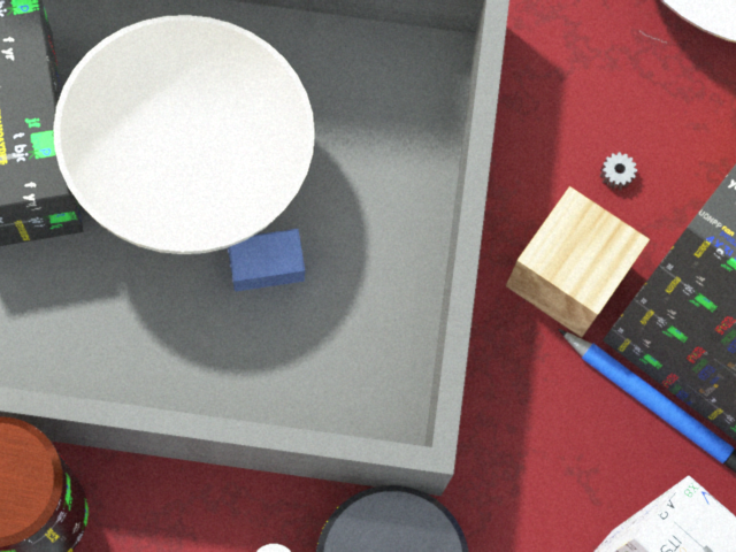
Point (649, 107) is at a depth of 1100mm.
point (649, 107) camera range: 1100mm
